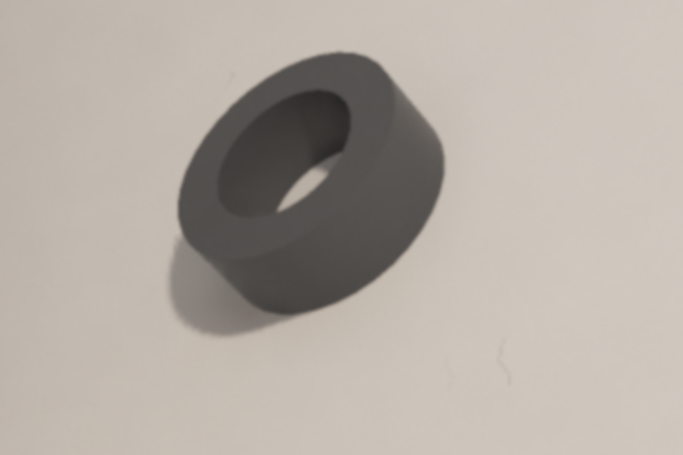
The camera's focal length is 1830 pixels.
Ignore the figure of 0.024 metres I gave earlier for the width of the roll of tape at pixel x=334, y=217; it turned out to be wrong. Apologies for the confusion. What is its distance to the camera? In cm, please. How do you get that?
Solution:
Physical size ≈ 5.0 cm
Endpoints: (222, 275), (404, 94)
Apparent size = √((404 − 222)² + (275 − 94)²) = 257 px
Depth = focal length × physical size ÷ apparent size = 1830 × 5.0 ÷ 257 = 35.6 cm
